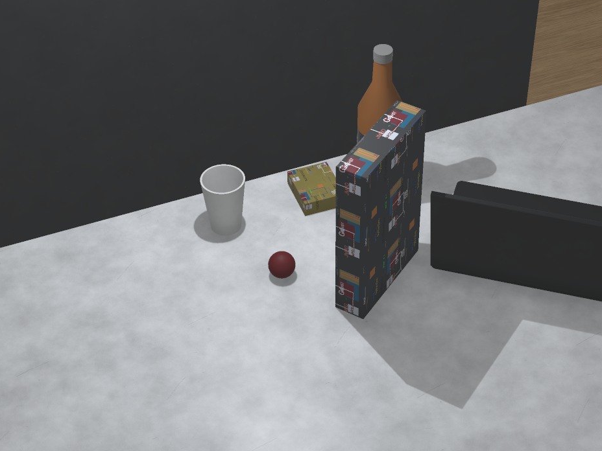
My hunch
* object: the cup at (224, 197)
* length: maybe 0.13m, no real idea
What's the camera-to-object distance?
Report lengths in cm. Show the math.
Real size ~ 11.6 cm
Endpoints: (222, 164), (222, 235)
Size in pixels = 235 - 164 = 71 px
Focal length ~ 1340 px
Depth = focal length * real size / size in pixels = 1340 * 11.6 / 71 = 218.9 cm
